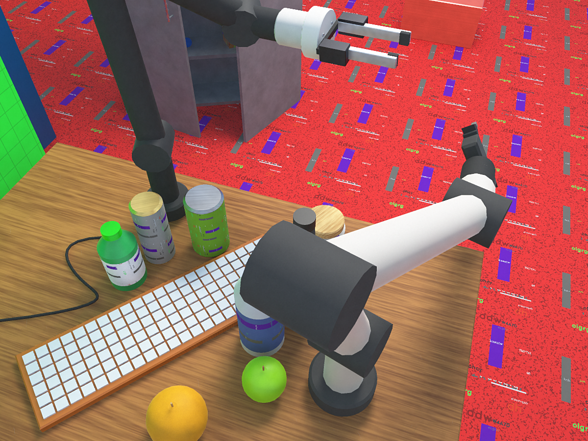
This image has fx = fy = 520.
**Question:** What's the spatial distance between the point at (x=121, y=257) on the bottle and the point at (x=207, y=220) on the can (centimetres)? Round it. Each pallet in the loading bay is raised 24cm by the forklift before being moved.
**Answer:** Roughly 14cm

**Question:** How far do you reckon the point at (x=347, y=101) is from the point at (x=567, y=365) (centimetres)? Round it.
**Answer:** Roughly 153cm

